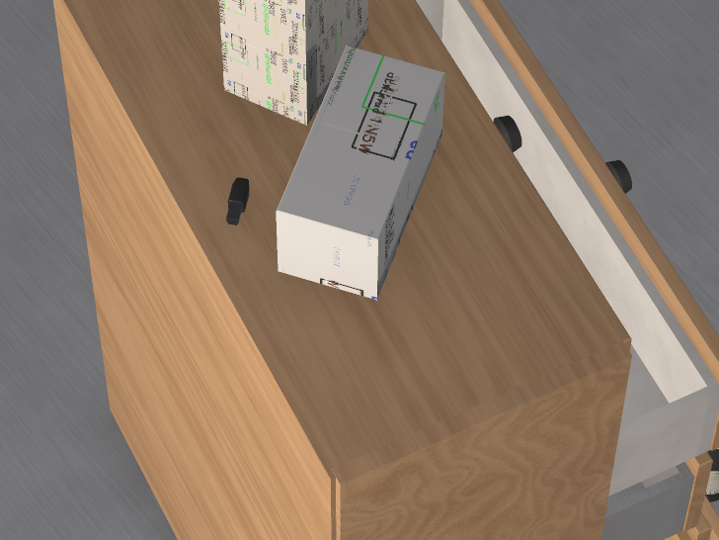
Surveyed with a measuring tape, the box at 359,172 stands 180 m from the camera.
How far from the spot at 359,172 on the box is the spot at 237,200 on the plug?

10 centimeters

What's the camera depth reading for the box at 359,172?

It looks closer to 182 centimeters, so I'd double-check that 180 m.

